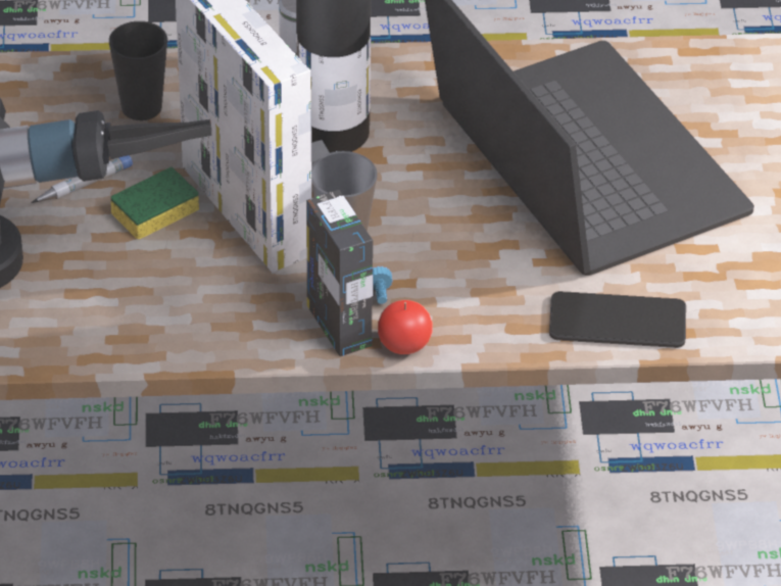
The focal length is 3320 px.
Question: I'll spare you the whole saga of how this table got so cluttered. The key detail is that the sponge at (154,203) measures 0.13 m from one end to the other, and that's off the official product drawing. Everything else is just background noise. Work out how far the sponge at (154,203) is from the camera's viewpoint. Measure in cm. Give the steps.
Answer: Actual size = 13.0 cm (as stated)
Edges: (118, 221), (190, 185)
Size in pixels = √((190 − 118)² + (221 − 185)²) = 80 px
Depth = focal length × actual size / size in pixels = 3320 × 13.0 / 80 = 539.5 cm
